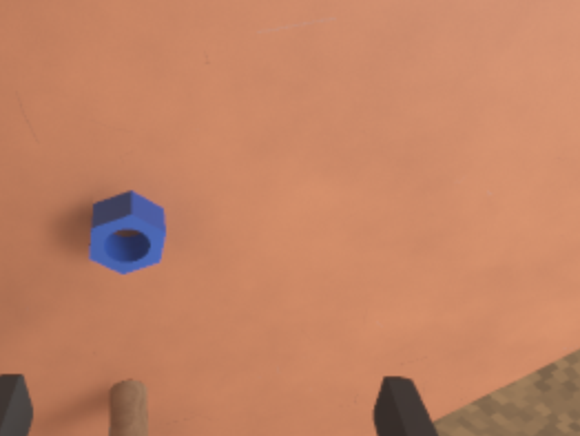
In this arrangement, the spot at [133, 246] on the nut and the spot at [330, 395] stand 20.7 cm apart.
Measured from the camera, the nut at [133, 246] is 23.8 cm away.
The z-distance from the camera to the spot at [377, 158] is 25 cm.
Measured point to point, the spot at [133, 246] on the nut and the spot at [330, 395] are 20.7 cm apart.
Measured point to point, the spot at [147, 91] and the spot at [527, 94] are 16.5 cm apart.
